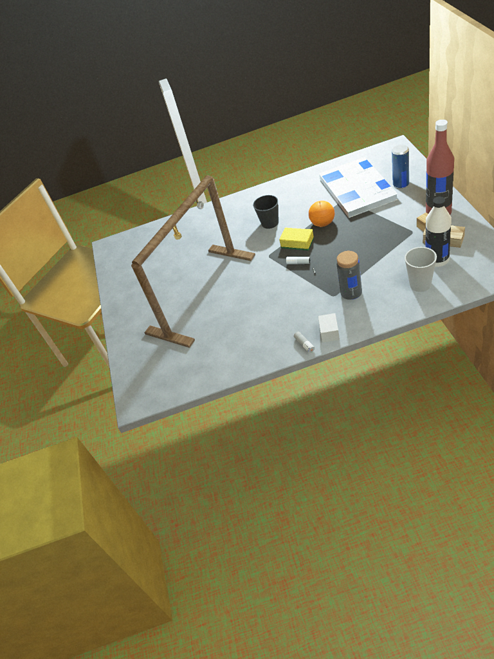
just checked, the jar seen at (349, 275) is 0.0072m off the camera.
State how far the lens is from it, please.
0.0072m can't be right. It looks like about 1.59m.
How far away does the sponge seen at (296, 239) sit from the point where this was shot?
1.83m.
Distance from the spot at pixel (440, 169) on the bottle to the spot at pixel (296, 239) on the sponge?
0.45m.
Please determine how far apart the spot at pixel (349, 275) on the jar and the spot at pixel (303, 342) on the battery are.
0.22m.
